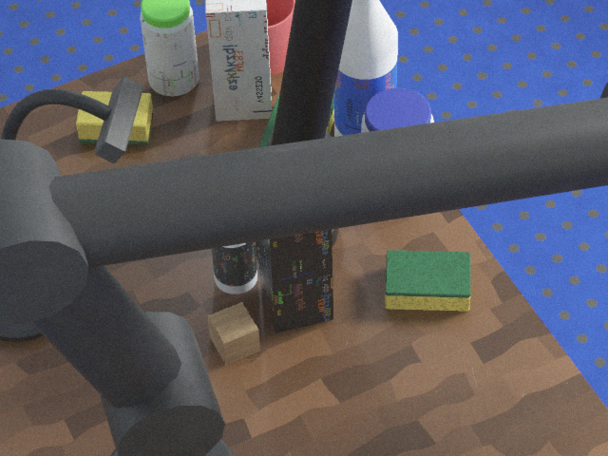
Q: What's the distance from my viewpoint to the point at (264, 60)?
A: Approx. 2.2 m.
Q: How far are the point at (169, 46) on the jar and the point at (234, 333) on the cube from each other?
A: Approx. 0.41 m.
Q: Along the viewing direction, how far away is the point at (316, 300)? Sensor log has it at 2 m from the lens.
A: 2 m.
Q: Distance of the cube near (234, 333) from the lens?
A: Approx. 1.98 m.
